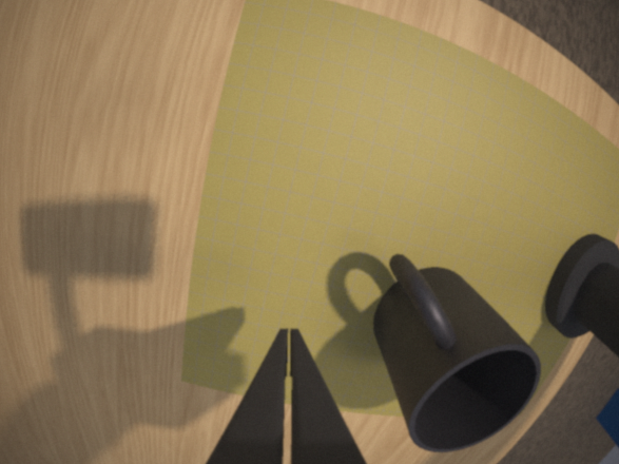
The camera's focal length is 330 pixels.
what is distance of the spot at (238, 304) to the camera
203 millimeters

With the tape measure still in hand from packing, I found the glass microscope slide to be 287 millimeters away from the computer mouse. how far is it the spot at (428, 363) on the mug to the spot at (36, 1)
331 millimeters

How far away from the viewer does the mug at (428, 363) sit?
133 millimeters

